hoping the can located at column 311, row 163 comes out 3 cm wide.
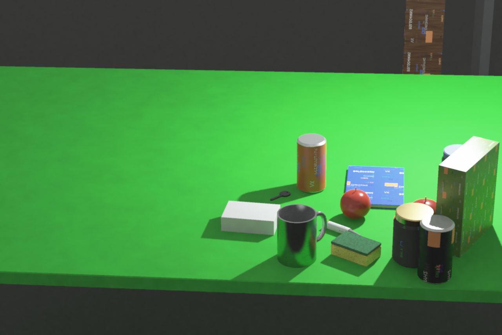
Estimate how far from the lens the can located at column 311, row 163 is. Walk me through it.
True size ~ 6.5 cm
Edges: (296, 163), (325, 163)
Size in the image = 325 - 296 = 29 px
Focal length ~ 1120 px
Distance = focal length * true size / size in the image = 1120 * 6.5 / 29 = 251.0 cm
